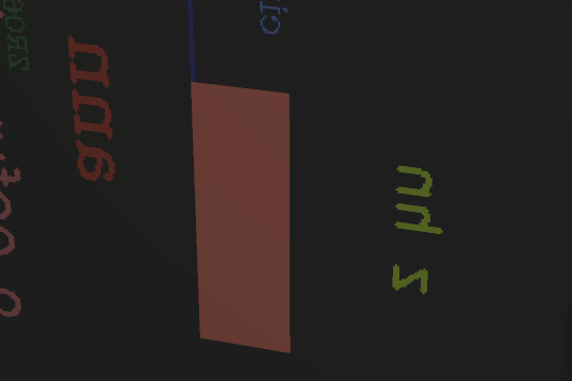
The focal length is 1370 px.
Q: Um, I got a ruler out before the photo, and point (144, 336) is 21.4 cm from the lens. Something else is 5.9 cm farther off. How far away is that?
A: 27.3 cm
